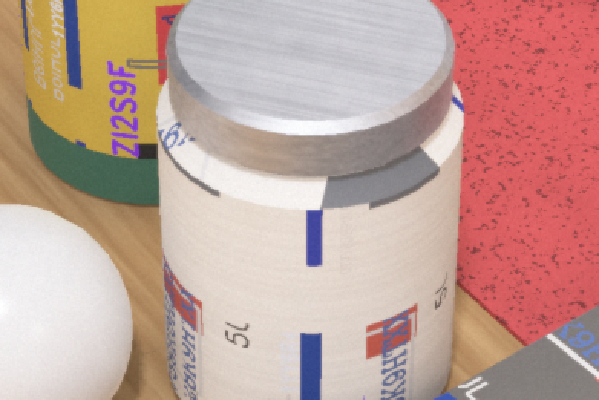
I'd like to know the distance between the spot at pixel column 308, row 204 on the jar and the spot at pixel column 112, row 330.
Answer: 60 mm
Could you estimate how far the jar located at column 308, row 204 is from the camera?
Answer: 561 mm
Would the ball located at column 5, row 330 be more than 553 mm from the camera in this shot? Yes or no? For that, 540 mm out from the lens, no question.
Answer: no
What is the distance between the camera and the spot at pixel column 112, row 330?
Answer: 553 mm
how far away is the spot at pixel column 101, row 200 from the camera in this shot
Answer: 640 mm
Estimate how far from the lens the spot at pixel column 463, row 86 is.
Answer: 671 mm
